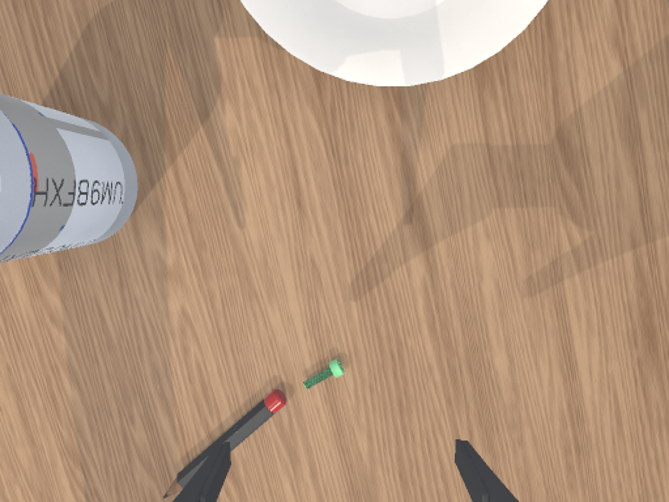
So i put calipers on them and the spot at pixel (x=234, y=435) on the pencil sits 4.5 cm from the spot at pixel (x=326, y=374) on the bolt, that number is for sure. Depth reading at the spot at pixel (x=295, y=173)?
The range from the camera to the spot at pixel (x=295, y=173) is 17.3 cm.
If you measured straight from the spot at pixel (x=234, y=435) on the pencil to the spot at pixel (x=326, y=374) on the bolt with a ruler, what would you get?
As the crow flies, the spot at pixel (x=234, y=435) on the pencil to the spot at pixel (x=326, y=374) on the bolt is 4.5 cm.
